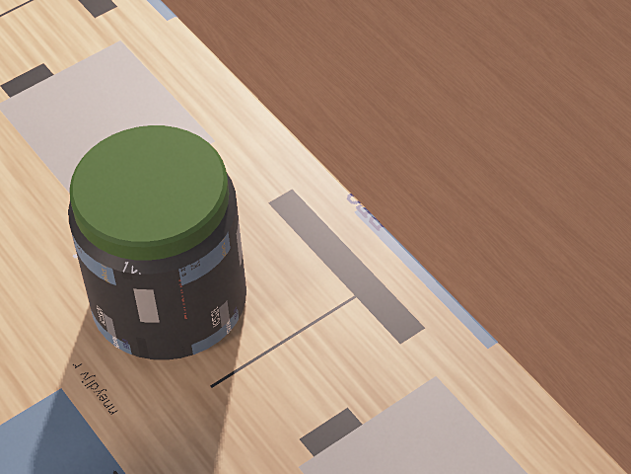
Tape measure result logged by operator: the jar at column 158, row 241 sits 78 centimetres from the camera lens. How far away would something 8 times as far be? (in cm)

624 centimetres.

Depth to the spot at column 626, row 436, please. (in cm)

185.9 centimetres.

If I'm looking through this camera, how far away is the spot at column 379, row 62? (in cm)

225.2 centimetres.

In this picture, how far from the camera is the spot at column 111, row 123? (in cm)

97.3 centimetres.

